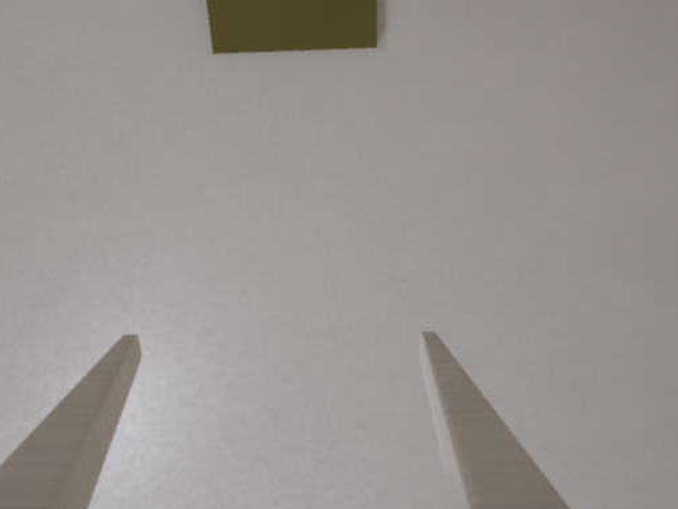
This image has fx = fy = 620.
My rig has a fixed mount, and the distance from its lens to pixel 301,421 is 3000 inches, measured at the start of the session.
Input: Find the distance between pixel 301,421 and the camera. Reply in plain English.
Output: It looks closer to 19 inches, so I'd double-check that 3000 inches.
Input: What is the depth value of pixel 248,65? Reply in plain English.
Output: 13.8 inches or so.
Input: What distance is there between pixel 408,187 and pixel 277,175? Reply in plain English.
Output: It comes to 3.2 inches.
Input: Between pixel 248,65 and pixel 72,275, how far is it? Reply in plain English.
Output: roughly 7.6 inches
